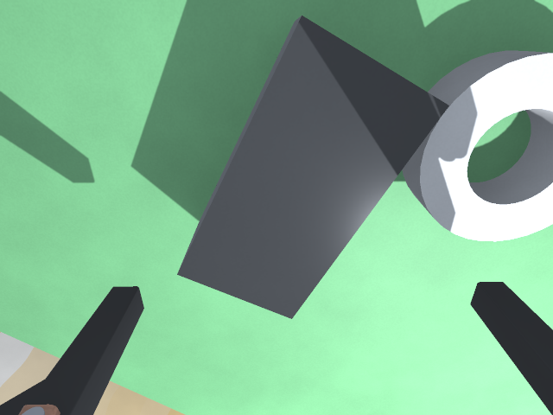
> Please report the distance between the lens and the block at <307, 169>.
9.2 cm.
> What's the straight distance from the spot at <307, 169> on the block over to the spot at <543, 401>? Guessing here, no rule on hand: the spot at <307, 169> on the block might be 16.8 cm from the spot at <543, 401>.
Straight line: 8 cm.
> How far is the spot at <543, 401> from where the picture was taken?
Looks like 7.9 cm.
